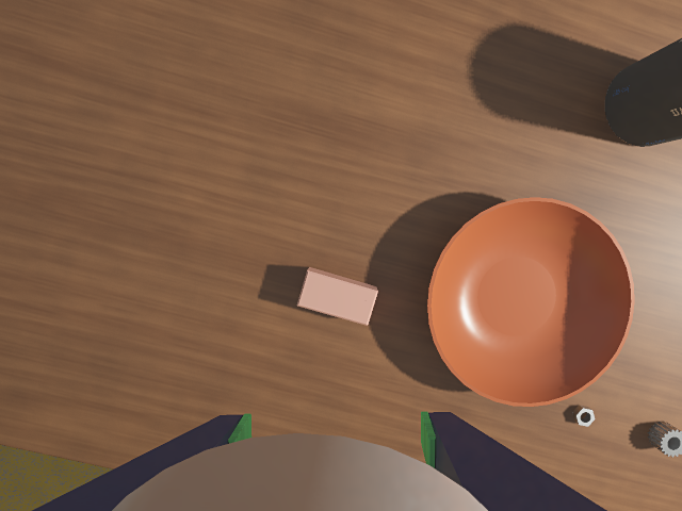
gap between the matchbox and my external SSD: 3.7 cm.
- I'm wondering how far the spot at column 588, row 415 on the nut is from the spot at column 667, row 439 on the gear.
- roughly 7.1 cm
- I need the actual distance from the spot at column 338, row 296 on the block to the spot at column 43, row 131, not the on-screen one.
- roughly 28.2 cm
